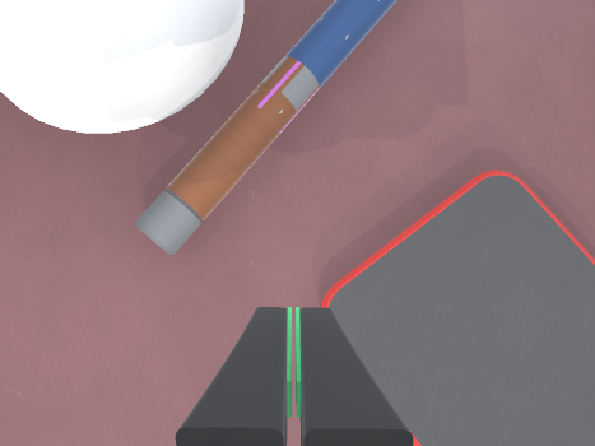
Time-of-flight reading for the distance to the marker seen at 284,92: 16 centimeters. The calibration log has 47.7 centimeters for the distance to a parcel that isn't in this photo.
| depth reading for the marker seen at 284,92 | 16 centimeters |
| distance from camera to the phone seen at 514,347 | 14.9 centimeters |
